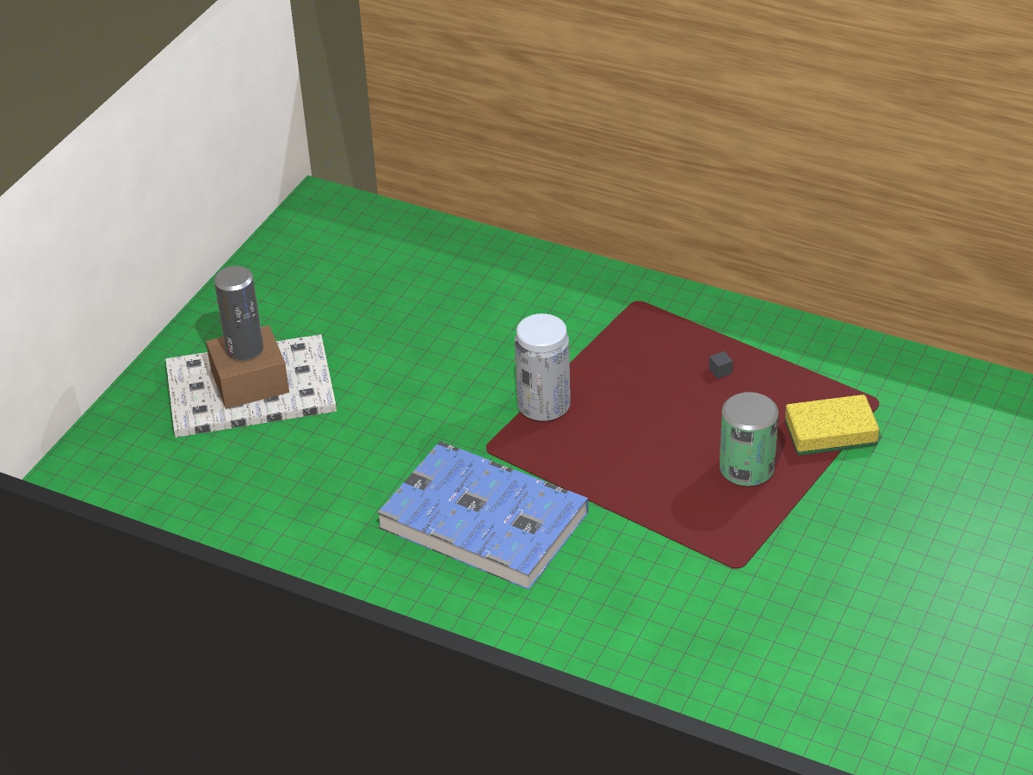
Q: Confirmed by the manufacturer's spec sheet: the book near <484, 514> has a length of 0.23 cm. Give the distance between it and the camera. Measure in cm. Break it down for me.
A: 0.23 cm can't be right, so I'll go by the picture.
Real size ≈ 23.5 cm
Edge pixels: (405, 481), (562, 545)
Size in the image = √((562 - 405)² + (545 - 481)²) = 170 px
Focal length ≈ 2040 px
Distance from the camera = focal length × real size / size in the image = 2040 × 23.5 / 170 = 282.0 cm
